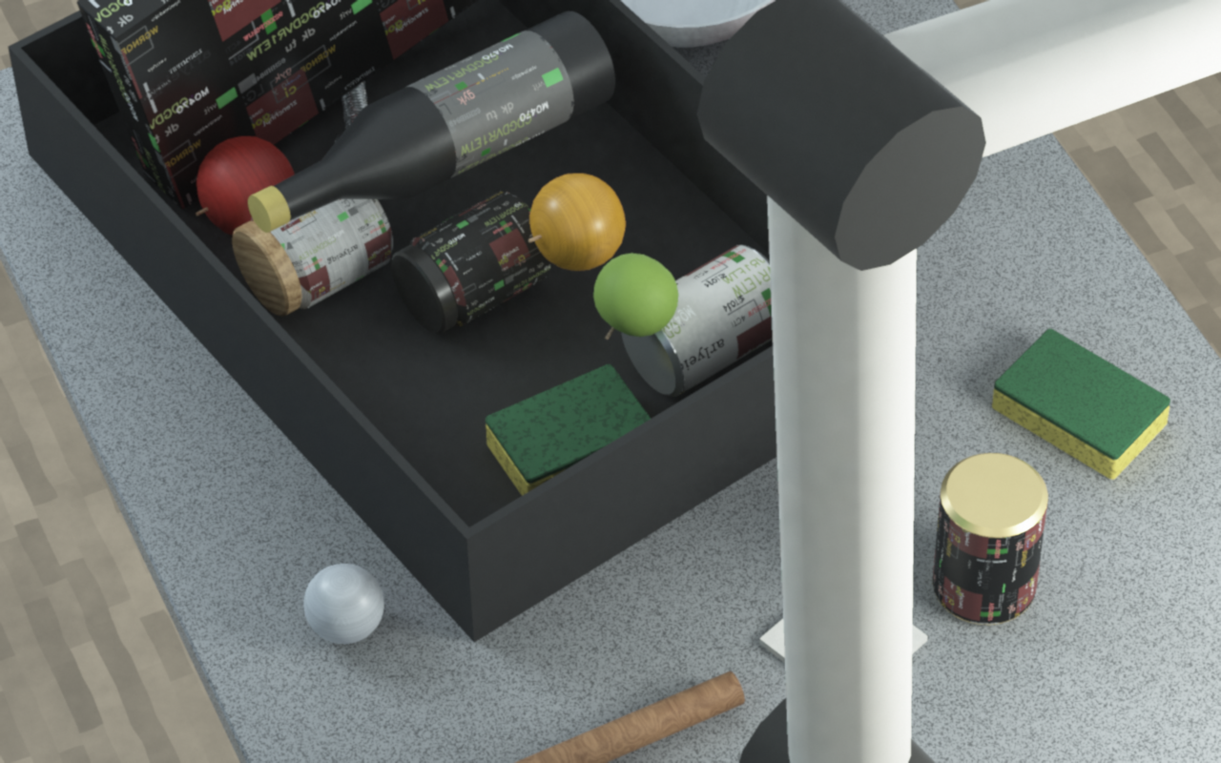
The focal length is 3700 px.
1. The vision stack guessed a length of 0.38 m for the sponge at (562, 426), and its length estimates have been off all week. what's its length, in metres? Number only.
0.11
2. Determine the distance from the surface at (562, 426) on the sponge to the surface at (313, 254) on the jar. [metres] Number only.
0.23
